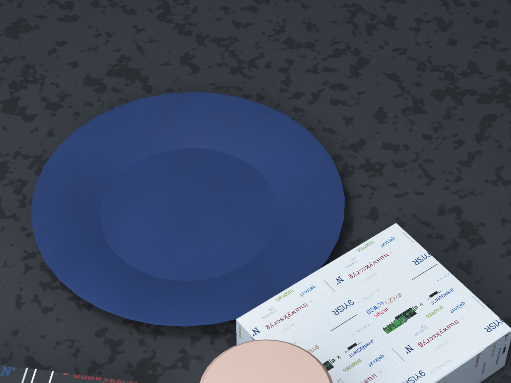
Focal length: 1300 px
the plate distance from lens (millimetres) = 860
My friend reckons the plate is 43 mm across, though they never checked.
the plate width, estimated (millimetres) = 203
